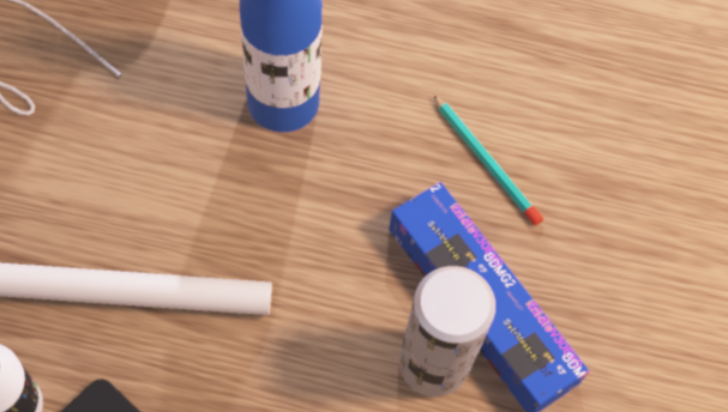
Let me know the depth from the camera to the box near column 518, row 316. Depth: 84.8 cm.
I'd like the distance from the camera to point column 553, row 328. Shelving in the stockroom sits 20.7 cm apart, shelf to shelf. I'd say 84.5 cm.
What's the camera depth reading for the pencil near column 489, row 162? 93.2 cm or so.
